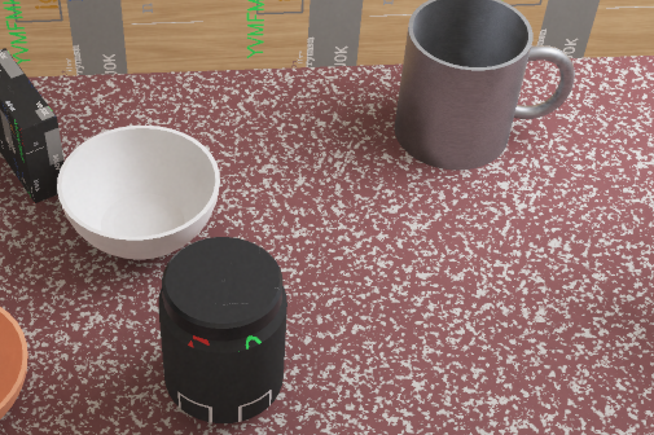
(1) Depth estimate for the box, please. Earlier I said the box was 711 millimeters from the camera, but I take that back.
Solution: 772 millimeters.
